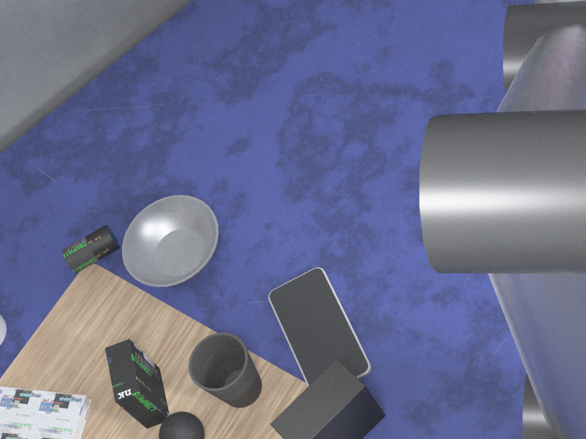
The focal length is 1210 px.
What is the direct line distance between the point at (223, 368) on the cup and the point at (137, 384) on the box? 10.3cm or so.
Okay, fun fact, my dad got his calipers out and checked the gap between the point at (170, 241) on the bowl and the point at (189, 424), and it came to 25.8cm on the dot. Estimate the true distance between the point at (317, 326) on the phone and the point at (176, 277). Straight line: 19.4cm.
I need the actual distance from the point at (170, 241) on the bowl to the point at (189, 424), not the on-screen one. 25.8cm, as you mentioned.
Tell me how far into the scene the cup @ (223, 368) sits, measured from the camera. The depth is 132.5cm.
